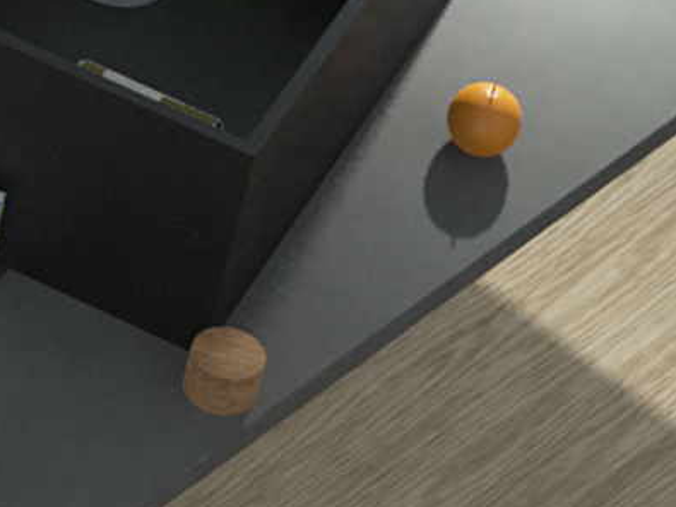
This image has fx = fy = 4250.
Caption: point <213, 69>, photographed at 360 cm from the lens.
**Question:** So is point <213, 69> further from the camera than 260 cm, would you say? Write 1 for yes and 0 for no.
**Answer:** 1

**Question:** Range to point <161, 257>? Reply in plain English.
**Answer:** Point <161, 257> sits 331 cm from the camera.

